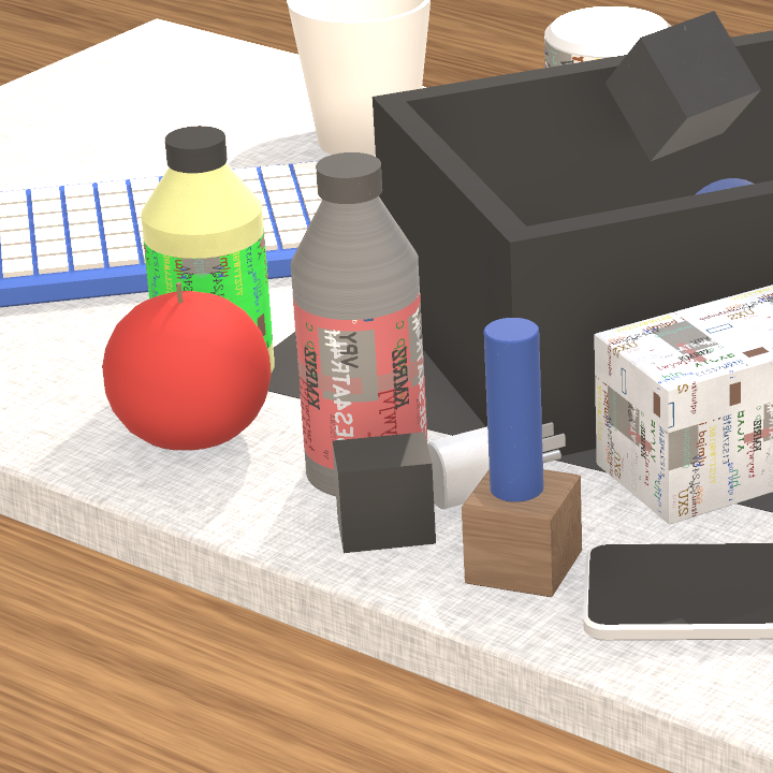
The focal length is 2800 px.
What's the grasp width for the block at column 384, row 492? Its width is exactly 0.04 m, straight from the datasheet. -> 0.04 m
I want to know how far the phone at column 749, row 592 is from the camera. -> Approximately 1.13 m
